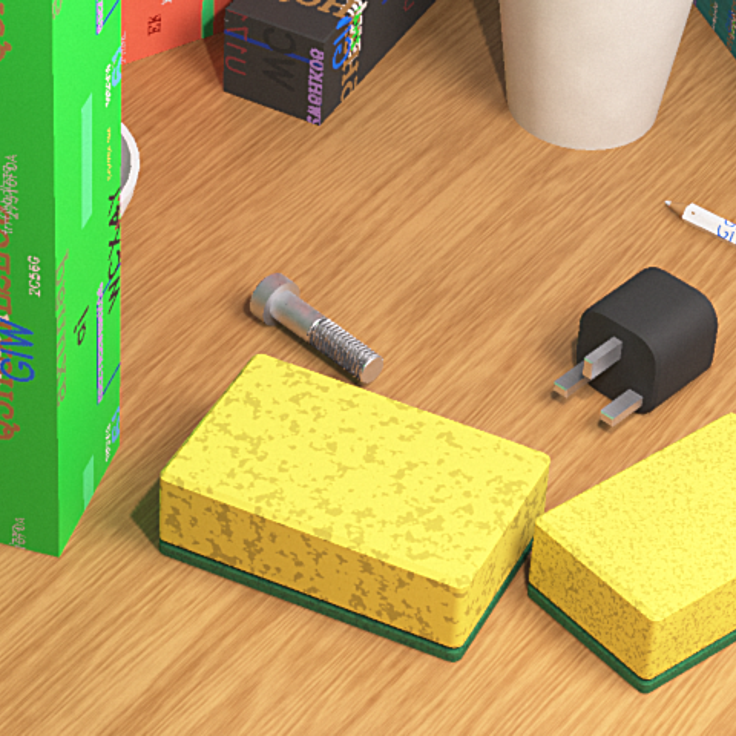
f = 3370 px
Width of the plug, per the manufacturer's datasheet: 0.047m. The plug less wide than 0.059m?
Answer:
Yes.
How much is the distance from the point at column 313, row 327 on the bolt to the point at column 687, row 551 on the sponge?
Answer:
About 0.165m.
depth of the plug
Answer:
About 1.066m.
